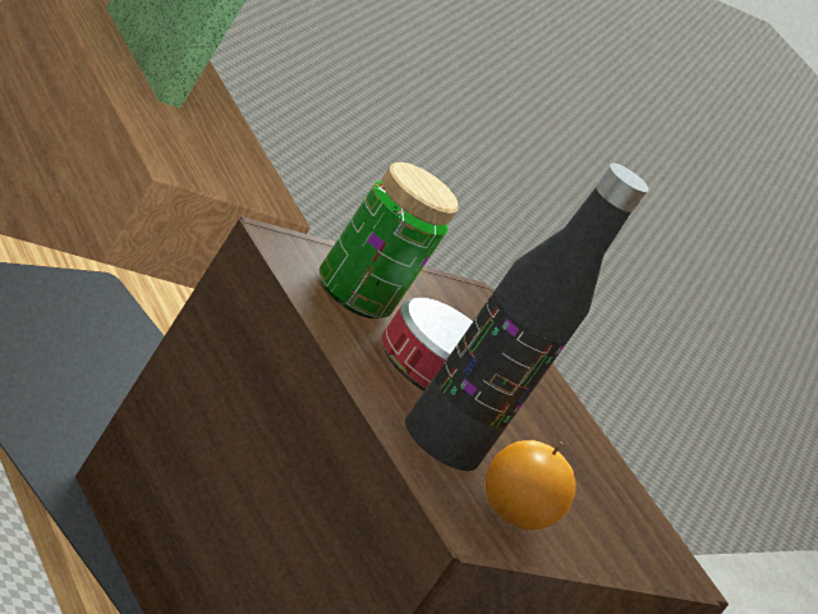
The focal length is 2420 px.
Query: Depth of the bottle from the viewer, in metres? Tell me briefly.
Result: Approximately 1.59 meters.
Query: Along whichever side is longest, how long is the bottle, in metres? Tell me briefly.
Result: Looks like 0.24 meters.
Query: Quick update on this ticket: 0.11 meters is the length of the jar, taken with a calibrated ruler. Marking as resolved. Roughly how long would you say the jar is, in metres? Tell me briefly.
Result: It's 0.11 meters long.
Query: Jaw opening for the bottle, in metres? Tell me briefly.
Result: 0.06 meters wide.
